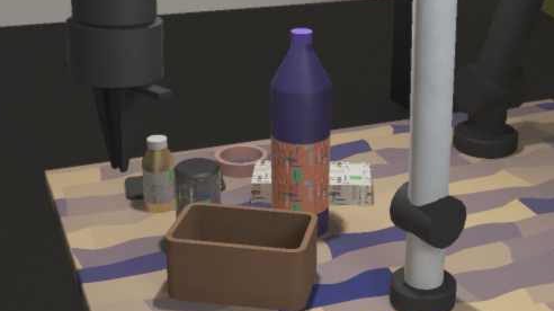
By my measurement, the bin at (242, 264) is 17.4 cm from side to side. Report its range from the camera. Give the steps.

True span = 17.4 cm (as stated)
Opposite edges: (165, 249), (316, 263)
Span in pixels = sqrt((316 - 165)^2 + (263 - 249)^2) = 152 px
Focal length: about 870 px
Distance from the camera = focal length * true span / span in pixels = 870 * 17.4 / 152 = 99.6 cm
